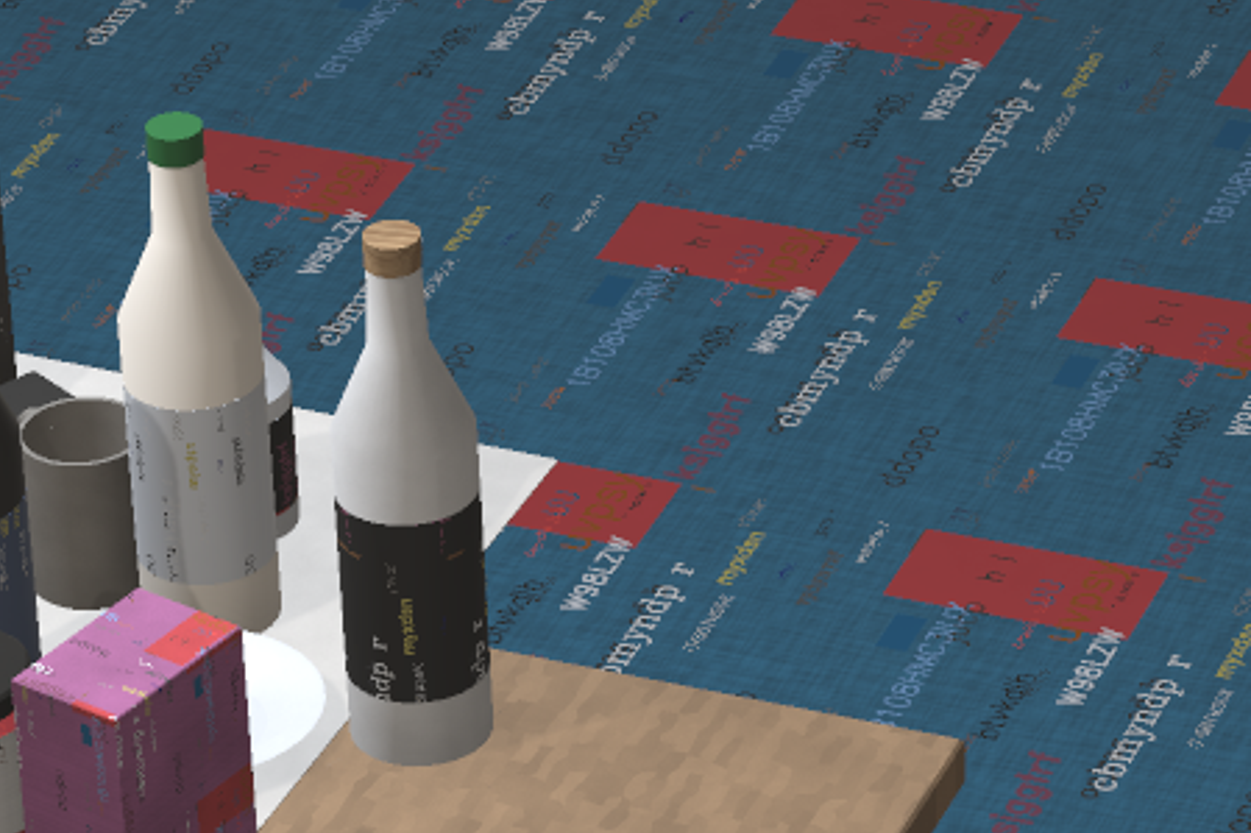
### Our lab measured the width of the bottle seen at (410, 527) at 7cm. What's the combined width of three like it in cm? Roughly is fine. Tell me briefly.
It works out to 21cm.

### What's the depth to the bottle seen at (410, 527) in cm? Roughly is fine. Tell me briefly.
That's 369cm.

